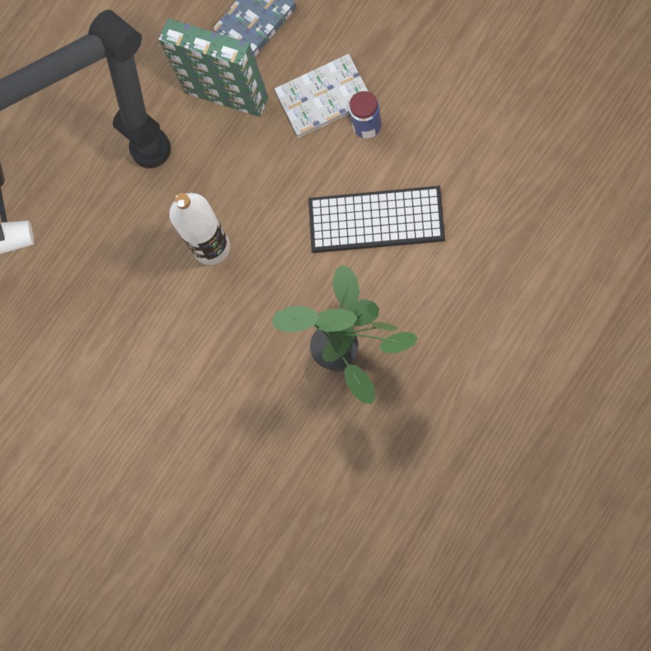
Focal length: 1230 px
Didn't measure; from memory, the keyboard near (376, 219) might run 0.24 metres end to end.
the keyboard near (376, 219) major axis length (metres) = 0.3
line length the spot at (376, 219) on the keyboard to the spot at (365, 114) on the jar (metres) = 0.24
